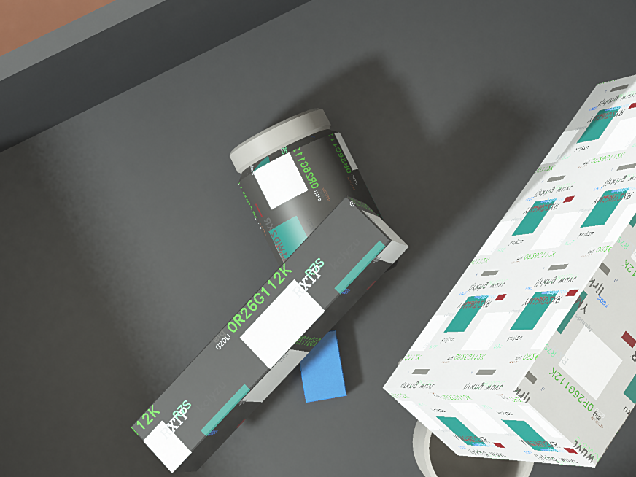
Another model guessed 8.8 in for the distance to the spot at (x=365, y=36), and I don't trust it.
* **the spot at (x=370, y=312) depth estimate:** 48.3 in.
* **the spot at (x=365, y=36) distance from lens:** 48.7 in.
